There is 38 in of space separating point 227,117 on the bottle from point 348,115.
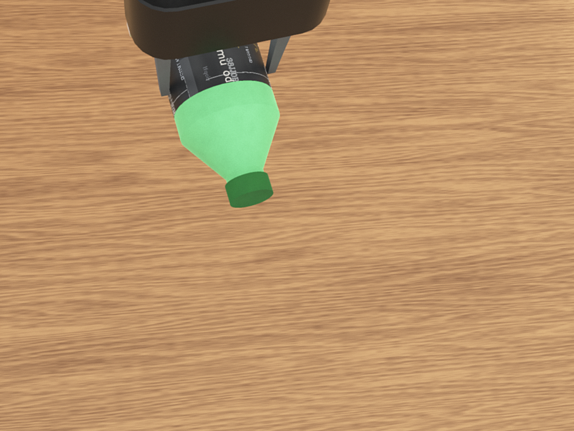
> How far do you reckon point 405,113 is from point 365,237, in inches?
9
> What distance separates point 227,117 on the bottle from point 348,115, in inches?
38
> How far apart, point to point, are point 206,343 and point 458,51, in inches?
27
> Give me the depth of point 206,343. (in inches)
55
